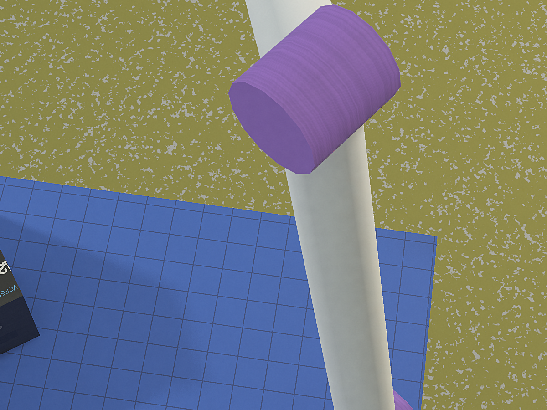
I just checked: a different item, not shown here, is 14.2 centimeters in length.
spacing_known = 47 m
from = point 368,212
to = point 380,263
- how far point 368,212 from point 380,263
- Roughly 47.4 centimeters. The 47 m figure must have the wrong number or unit.
